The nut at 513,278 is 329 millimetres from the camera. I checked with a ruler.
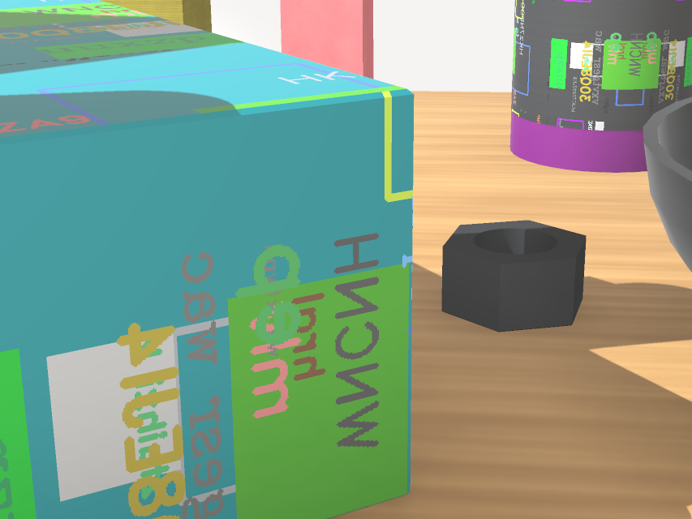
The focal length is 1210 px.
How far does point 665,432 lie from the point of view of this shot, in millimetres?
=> 275 millimetres
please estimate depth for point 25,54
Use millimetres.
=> 264 millimetres
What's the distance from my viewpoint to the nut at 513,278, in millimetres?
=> 329 millimetres
